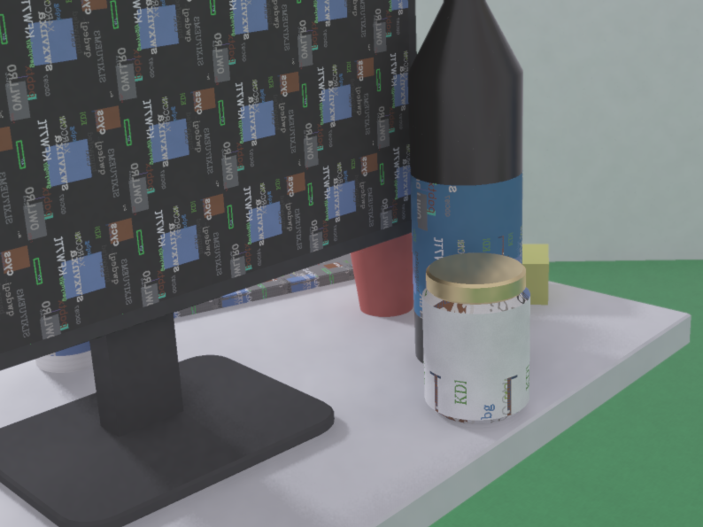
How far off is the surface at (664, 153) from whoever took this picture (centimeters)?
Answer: About 369.2cm.
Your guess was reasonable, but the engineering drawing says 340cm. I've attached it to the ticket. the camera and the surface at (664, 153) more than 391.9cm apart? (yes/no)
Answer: no
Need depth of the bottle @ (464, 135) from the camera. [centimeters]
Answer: Depth: 76.6cm.
